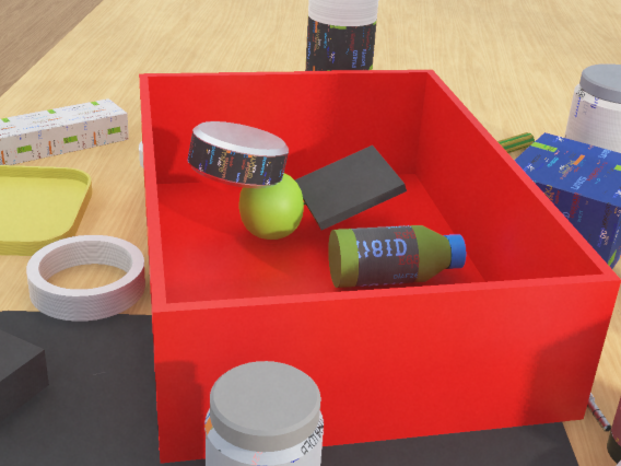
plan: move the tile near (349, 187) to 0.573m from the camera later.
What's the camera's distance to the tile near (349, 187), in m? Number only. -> 0.793
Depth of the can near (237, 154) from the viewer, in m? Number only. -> 0.715
